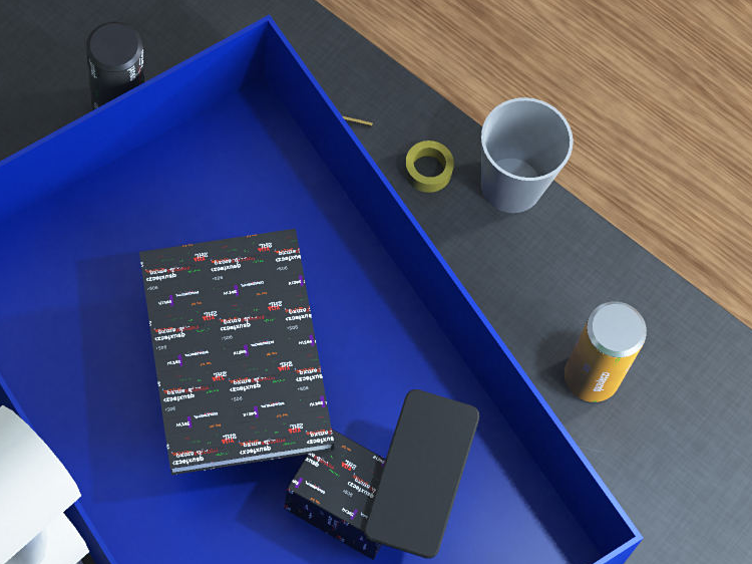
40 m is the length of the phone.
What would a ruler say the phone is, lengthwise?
About 0.14 m, going by the photo. Is 40 m a typo?
